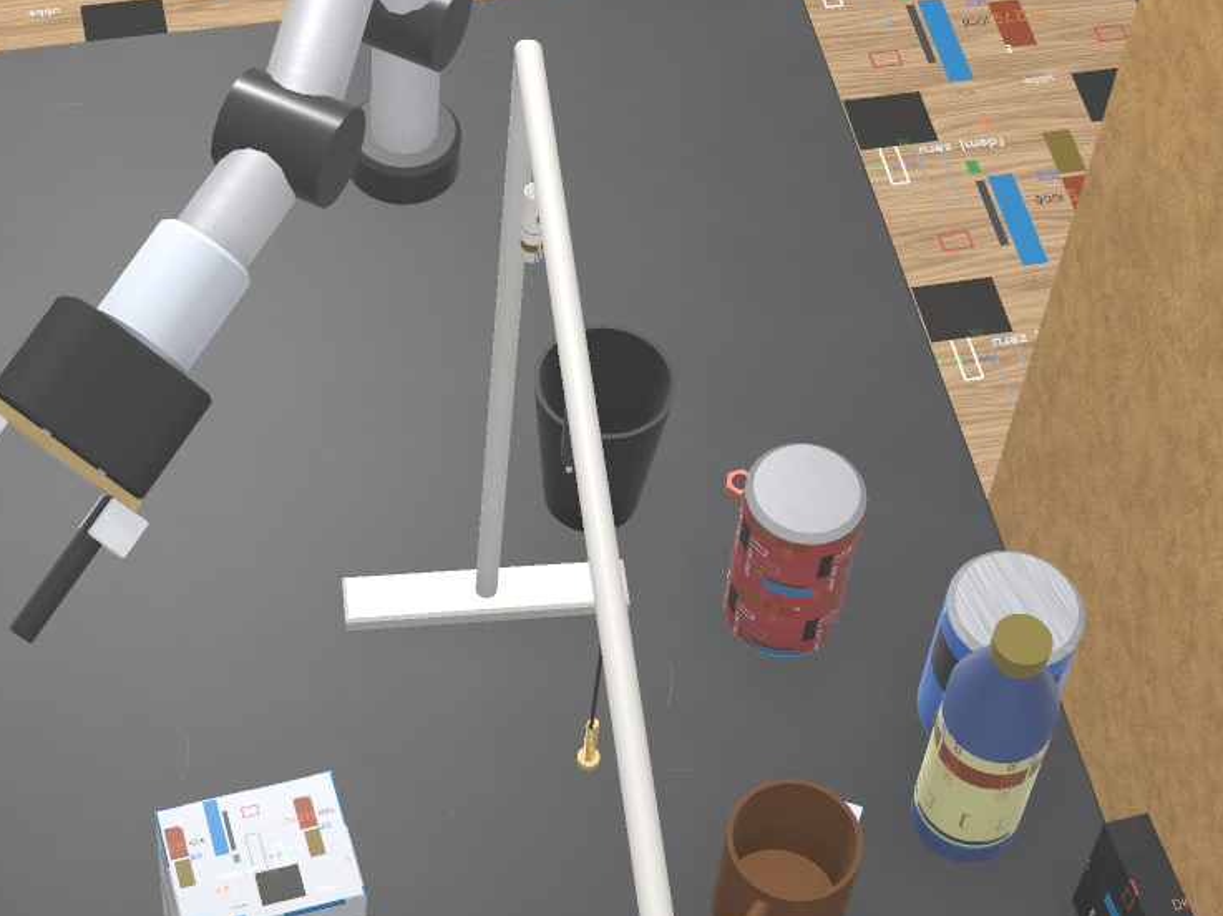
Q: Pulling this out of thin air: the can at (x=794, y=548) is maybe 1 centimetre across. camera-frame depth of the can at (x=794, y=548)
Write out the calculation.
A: Physical size ≈ 6.4 cm
Edge pixels: (736, 538), (851, 561)
Size in pixels = √((851 − 736)² + (561 − 538)²) = 117 px
Focal length ≈ 2950 px
Depth = focal length × physical size ÷ size in pixels = 2950 × 6.4 ÷ 117 = 161.4 cm
